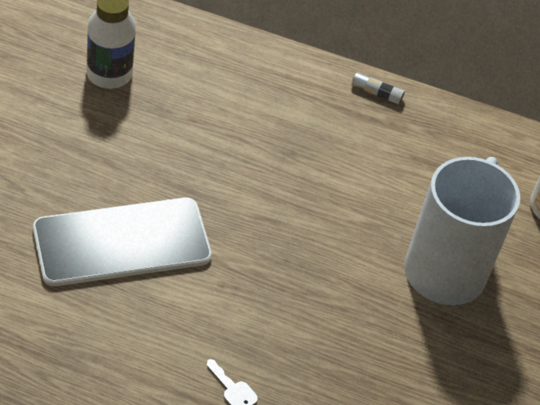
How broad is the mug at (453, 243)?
The mug at (453, 243) measures 70 mm across.
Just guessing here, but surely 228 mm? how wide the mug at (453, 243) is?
Measured across, the mug at (453, 243) comes to 70 mm.
